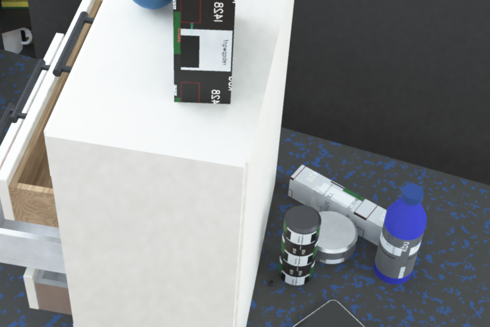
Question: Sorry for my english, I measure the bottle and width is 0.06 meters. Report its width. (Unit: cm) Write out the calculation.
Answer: True size ≈ 6.0 cm (as stated)
No estimate is needed, so the answer is 6.0 cm.
